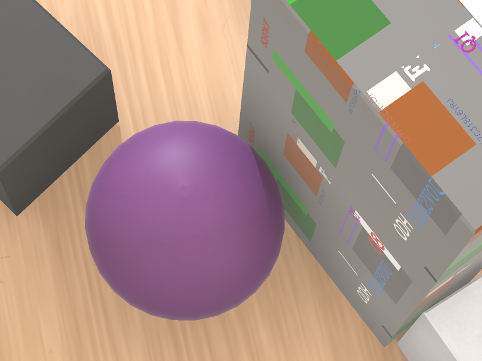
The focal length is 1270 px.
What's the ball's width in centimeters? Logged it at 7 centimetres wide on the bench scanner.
7
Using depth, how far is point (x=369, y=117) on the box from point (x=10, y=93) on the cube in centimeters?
16
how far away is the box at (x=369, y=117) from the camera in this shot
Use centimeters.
34.4
